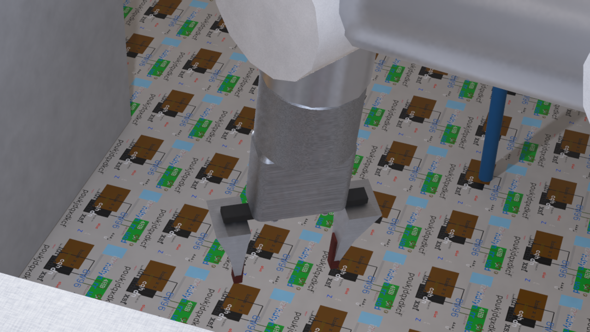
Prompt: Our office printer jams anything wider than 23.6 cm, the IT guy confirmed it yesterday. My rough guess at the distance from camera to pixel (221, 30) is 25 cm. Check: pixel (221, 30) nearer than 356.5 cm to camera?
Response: yep

